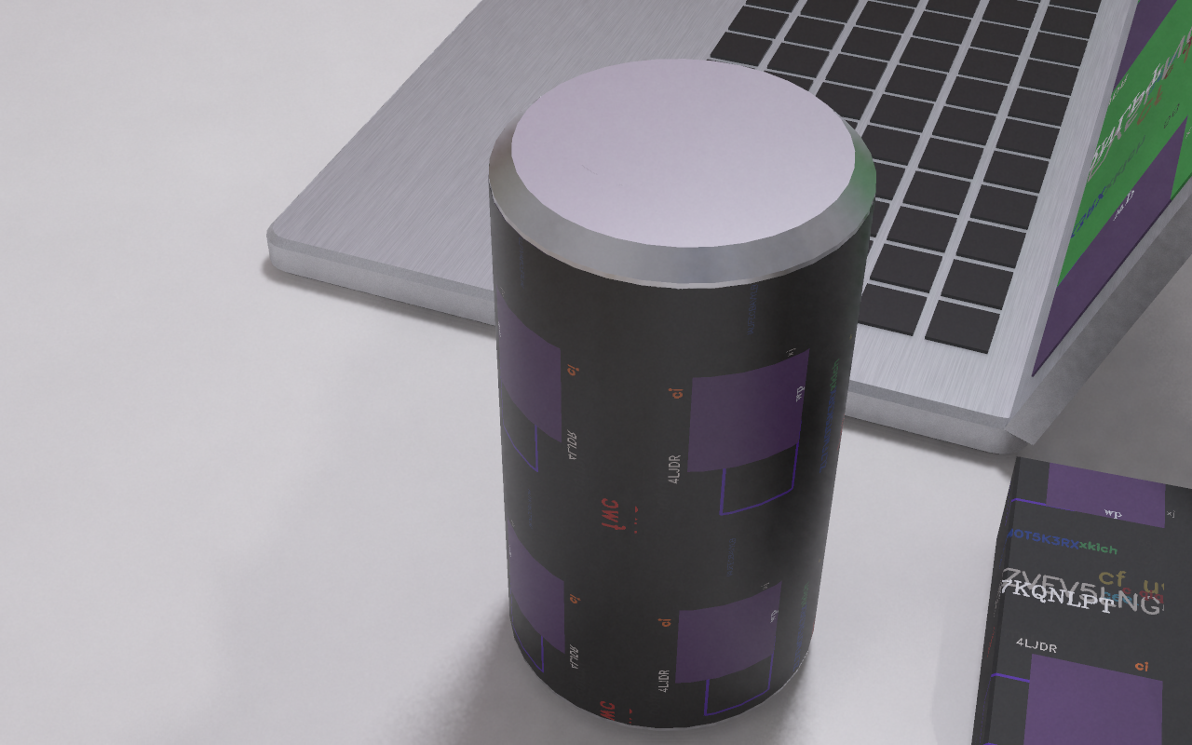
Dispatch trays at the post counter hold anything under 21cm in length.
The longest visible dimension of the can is 13.2cm.
